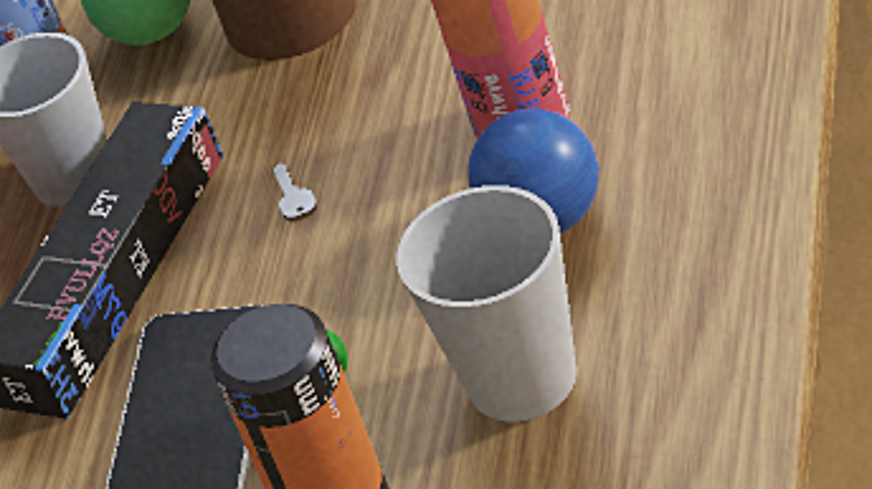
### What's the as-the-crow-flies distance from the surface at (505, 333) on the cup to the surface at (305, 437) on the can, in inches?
4.4 inches

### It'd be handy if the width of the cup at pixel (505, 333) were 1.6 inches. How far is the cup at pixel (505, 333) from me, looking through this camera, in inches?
46.7 inches

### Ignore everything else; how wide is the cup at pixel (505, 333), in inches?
2.7 inches

